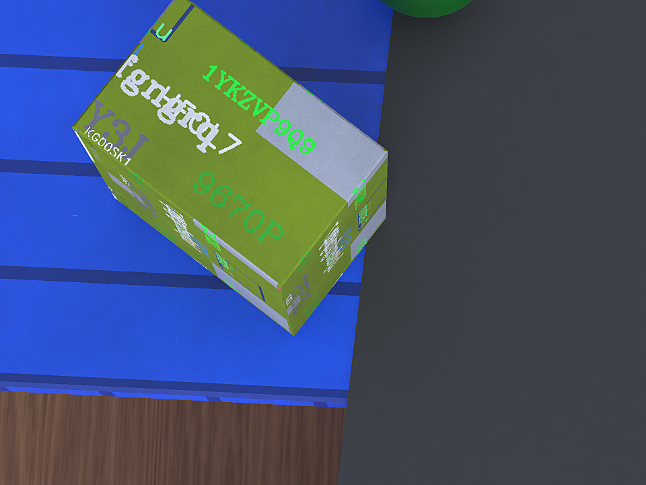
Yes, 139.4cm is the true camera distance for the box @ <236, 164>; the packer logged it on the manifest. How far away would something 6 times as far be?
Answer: 836.4cm
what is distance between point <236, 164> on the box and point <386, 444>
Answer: 27.8cm
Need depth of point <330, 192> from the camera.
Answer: 139.1cm
